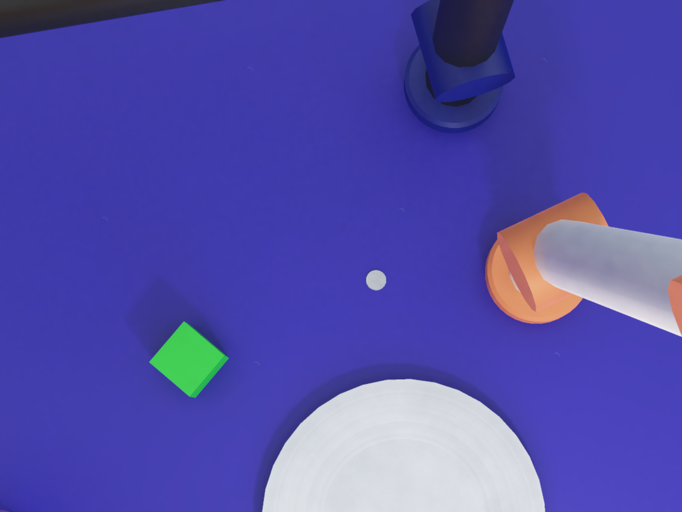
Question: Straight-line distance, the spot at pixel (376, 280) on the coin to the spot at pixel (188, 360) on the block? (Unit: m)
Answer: It comes to 0.2m.

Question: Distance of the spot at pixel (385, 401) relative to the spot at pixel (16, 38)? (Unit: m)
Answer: They're about 0.51m apart.

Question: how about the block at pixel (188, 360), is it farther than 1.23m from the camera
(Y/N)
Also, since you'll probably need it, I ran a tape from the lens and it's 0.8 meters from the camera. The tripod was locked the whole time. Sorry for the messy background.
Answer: N.

